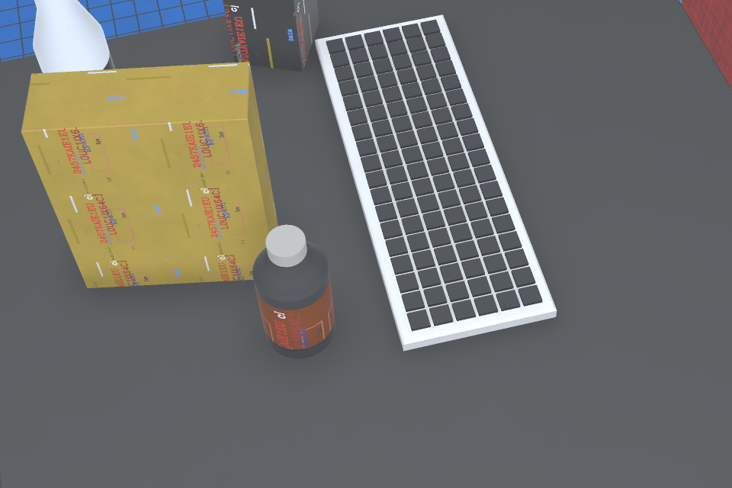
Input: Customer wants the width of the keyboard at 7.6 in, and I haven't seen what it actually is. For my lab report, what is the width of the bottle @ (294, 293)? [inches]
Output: 2.2 in
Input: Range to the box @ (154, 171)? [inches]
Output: 35.7 in
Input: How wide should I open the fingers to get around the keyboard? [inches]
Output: 5.1 in
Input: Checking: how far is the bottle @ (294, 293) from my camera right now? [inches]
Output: 35.9 in
